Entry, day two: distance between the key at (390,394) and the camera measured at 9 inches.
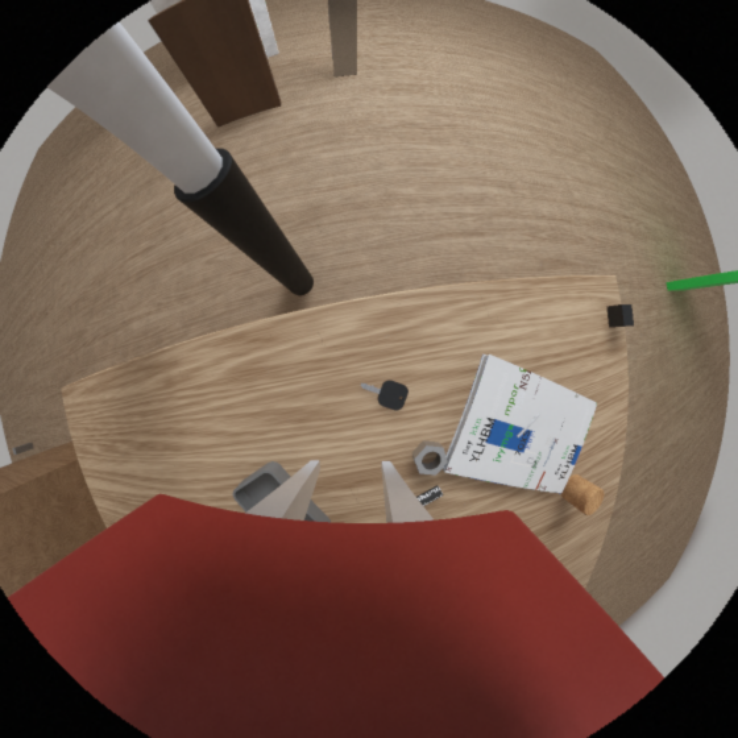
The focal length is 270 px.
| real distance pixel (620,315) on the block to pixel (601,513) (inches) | 12 |
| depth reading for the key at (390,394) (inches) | 9 |
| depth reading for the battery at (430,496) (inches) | 9 |
